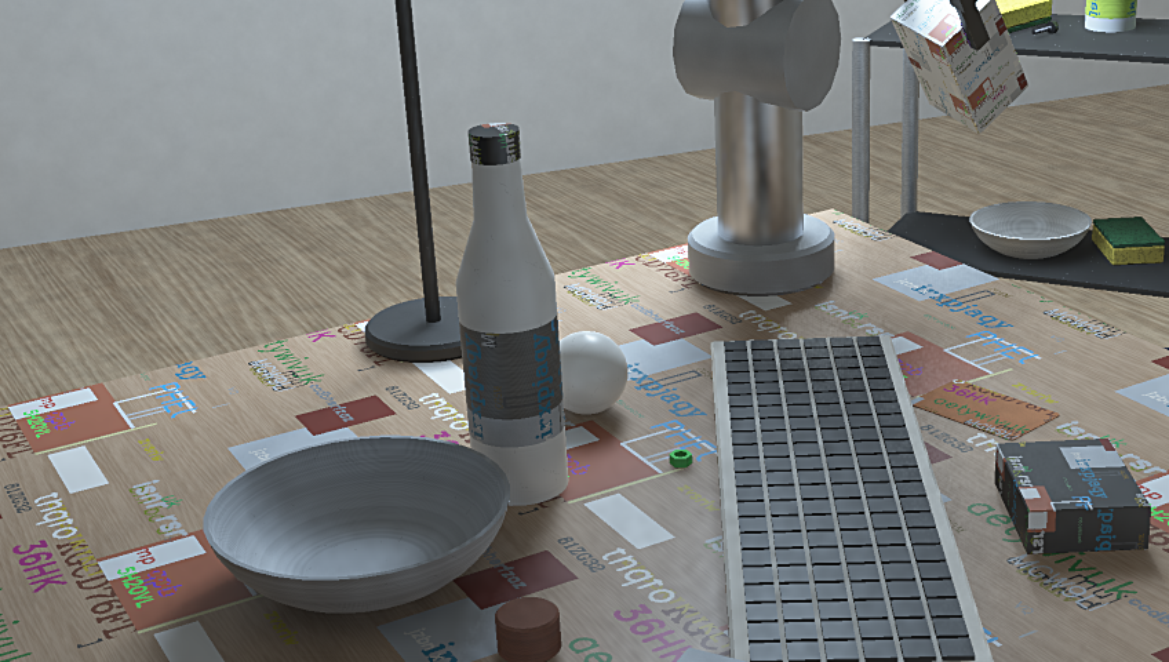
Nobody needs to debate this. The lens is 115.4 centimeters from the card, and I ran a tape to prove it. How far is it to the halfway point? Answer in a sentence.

That comes to 57.7 centimeters.

